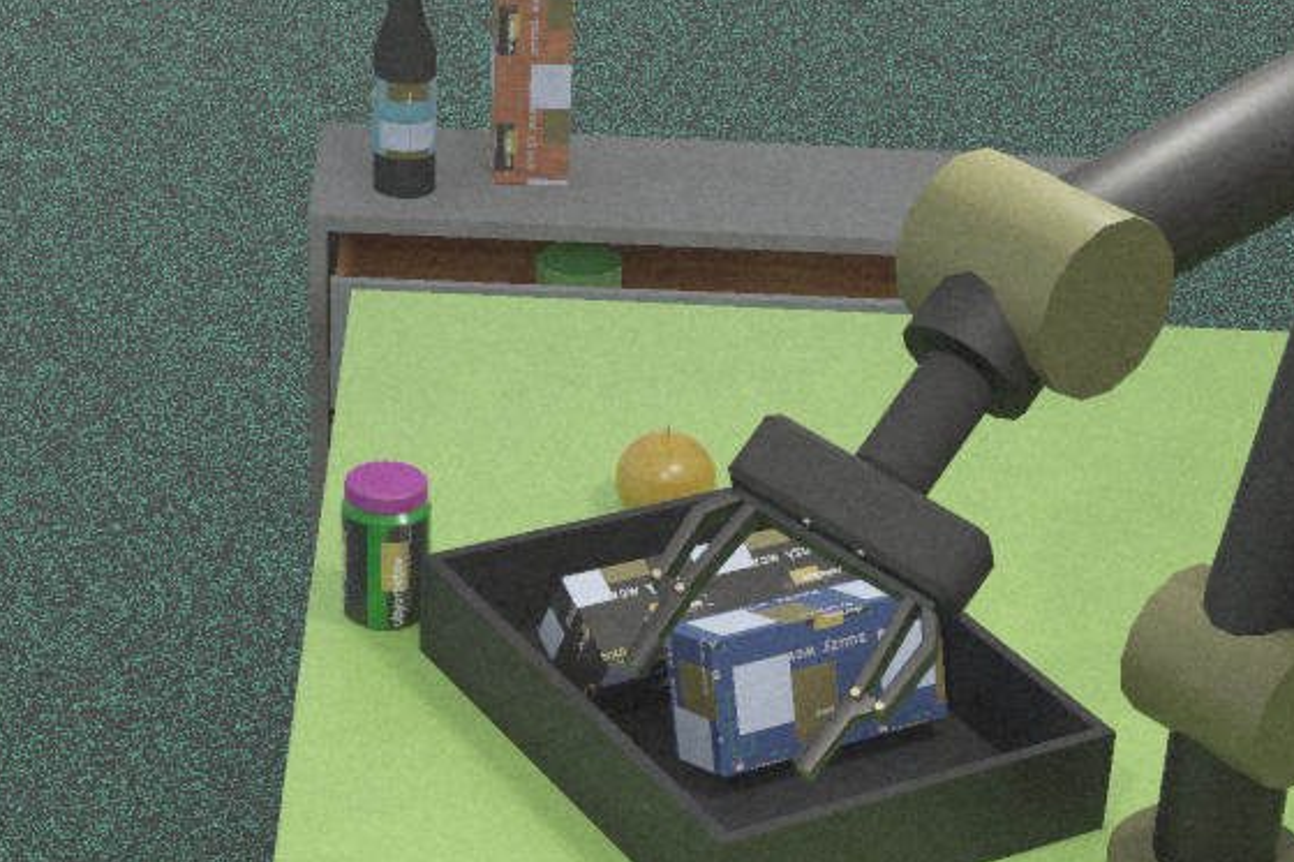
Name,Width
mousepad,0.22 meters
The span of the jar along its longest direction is 0.12 meters.
